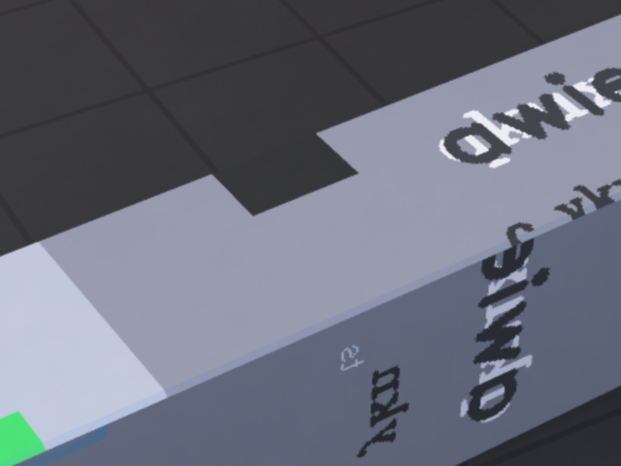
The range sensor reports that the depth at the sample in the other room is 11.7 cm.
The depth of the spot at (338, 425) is 29.2 cm.
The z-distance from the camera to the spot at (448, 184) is 30.1 cm.
